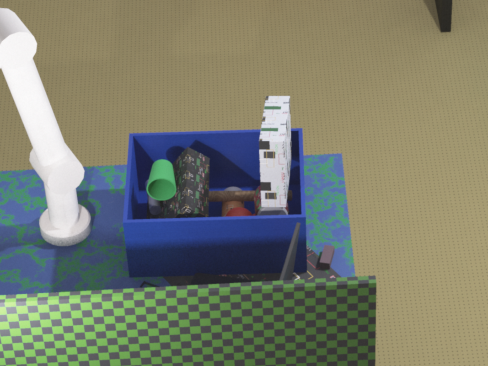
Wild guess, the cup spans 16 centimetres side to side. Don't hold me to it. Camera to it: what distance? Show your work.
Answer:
True size ≈ 5.7 cm
Opposite edges: (148, 180), (174, 180)
Size in the image = 174 − 148 = 26 px
Focal length ≈ 1780 px
Depth = focal length × true size / size in the image = 1780 × 5.7 / 26 = 390.2 cm
